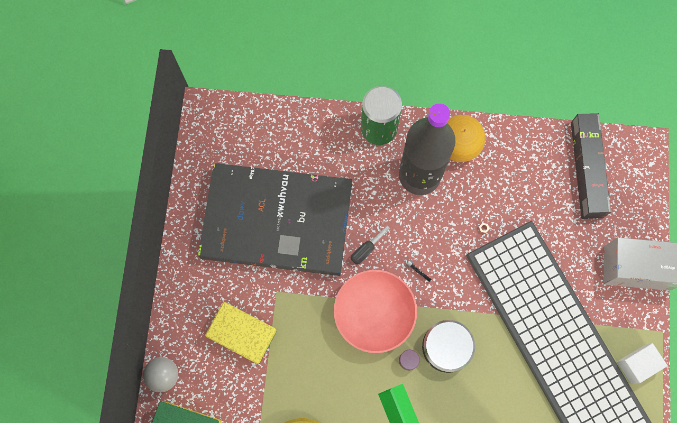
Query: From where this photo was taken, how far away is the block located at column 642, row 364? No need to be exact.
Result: The camera is separated from the block located at column 642, row 364 by 4 ft.
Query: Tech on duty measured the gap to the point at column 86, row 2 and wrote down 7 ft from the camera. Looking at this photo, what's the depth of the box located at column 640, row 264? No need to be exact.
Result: The range from the camera to the box located at column 640, row 264 is 4 ft.
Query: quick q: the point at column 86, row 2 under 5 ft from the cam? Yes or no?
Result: No
